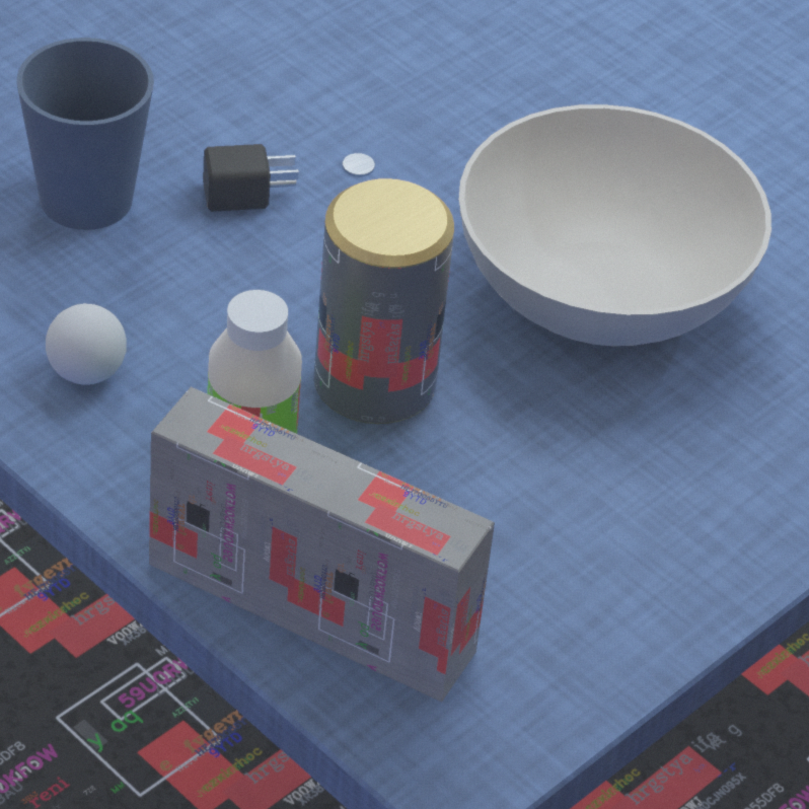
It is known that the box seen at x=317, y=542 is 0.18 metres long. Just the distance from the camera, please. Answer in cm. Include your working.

Real size ≈ 18.0 cm (given)
Edge pixels: (150, 463), (480, 618)
Size in the image = √((480 − 150)² + (618 − 463)²) = 365 px
Focal length ≈ 2860 px
Distance = focal length × real size / size in the image = 2860 × 18.0 / 365 = 141.0 cm
